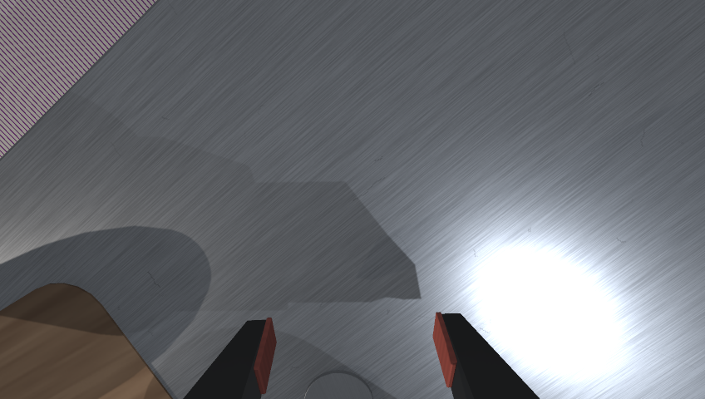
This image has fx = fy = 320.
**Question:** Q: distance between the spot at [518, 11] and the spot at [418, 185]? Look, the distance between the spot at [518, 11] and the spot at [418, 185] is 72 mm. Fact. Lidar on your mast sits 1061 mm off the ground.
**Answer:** The stated value is 72 mm.

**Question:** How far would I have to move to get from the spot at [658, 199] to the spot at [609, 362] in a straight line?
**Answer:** 72 mm

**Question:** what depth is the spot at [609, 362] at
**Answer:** That's 139 mm.

